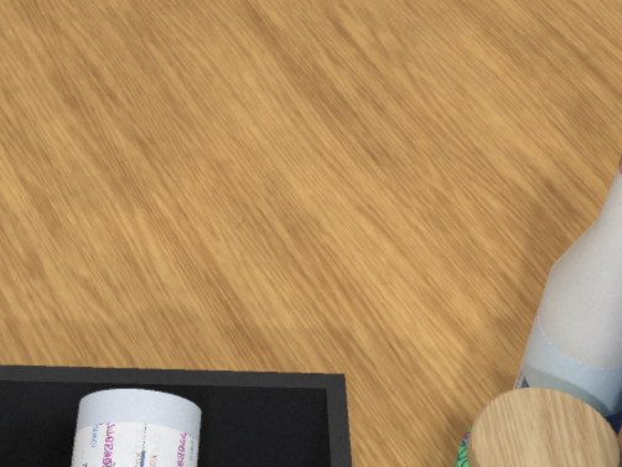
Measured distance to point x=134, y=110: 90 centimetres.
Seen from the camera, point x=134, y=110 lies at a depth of 90 centimetres.
